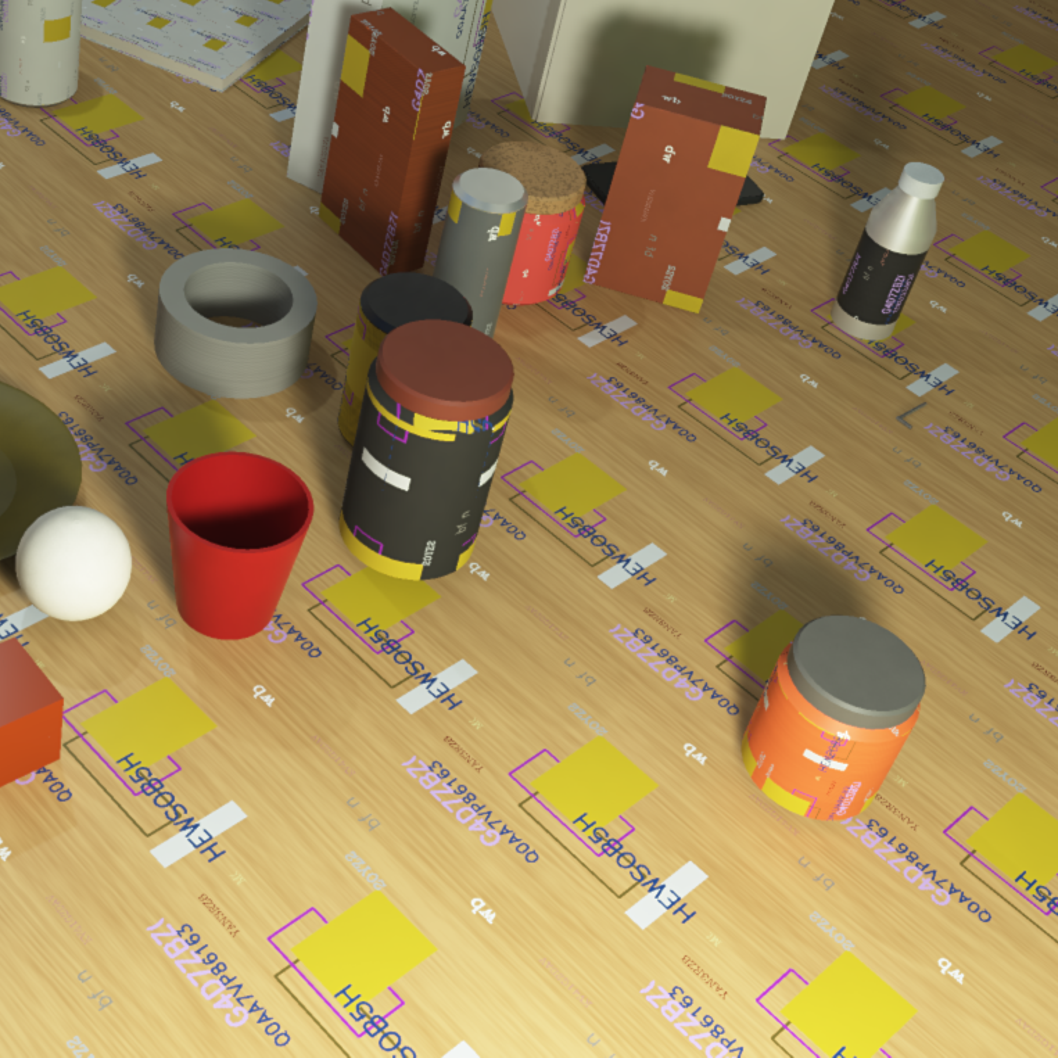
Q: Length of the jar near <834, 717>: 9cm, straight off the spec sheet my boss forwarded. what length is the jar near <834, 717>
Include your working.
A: Actual size = 9.0 cm (your figure)
There's nothing to calculate: the length is 9.0 cm.
